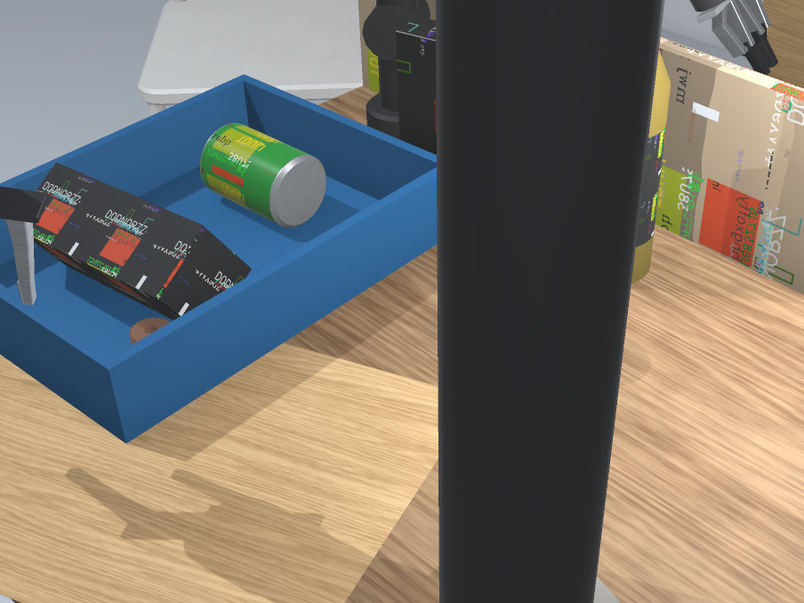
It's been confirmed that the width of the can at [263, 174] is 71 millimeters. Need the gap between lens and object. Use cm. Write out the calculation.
Physical size = 7.1 cm (your figure)
Opposite edges: (246, 207), (279, 141)
Size in pixels = sqrt((279 - 246)^2 + (207 - 141)^2) = 74 px
Focal length ≈ 1200 px
Depth = focal length * physical size / size in pixels = 1200 * 7.1 / 74 = 115.1 cm
